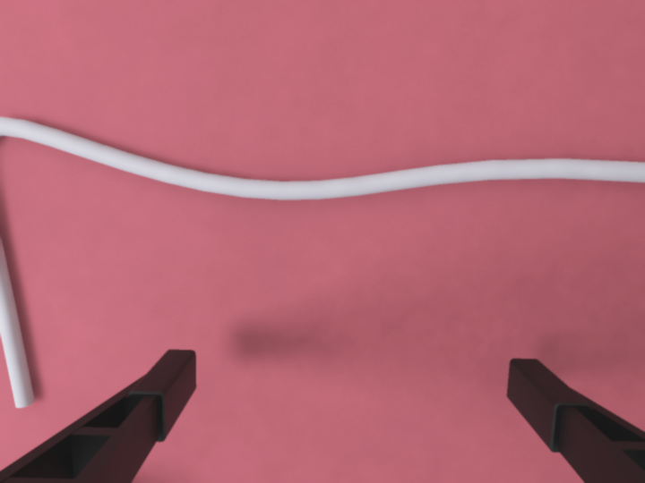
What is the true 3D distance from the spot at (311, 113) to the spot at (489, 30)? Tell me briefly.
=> 2.4 inches
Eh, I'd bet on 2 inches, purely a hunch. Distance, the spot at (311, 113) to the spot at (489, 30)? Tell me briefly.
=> About 2.4 inches.
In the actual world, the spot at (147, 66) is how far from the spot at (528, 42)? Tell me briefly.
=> Straight line: 4.8 inches.
